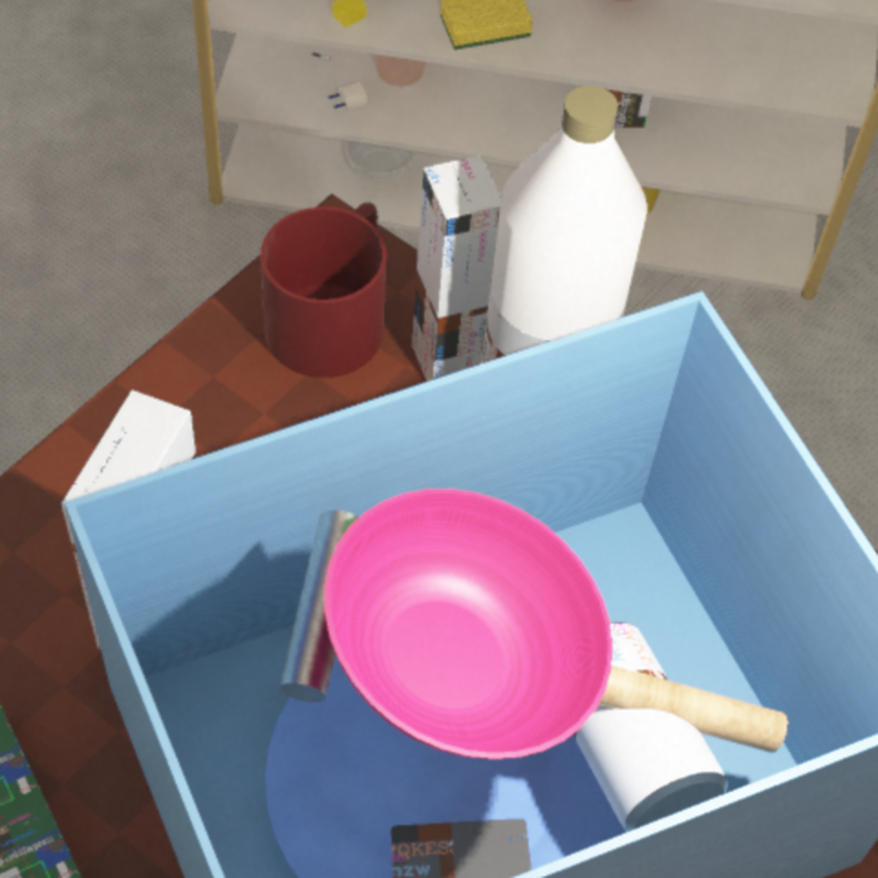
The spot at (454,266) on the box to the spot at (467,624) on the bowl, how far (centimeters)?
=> Roughly 29.4 centimeters
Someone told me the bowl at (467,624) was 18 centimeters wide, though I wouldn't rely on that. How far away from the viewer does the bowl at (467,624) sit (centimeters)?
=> Roughly 96.6 centimeters
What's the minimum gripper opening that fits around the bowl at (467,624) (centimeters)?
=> Roughly 16.5 centimeters
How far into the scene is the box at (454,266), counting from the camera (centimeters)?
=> Roughly 113.2 centimeters
